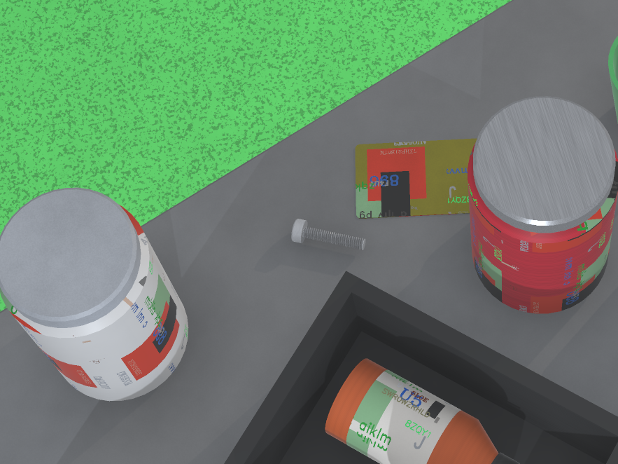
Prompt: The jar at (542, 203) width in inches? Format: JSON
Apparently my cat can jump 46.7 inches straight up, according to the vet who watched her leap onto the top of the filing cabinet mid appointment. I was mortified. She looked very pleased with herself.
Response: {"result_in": 3.3}

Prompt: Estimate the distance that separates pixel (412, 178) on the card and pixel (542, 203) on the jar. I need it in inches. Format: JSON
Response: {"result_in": 7.3}

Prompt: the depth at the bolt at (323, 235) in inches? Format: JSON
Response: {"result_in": 41.8}

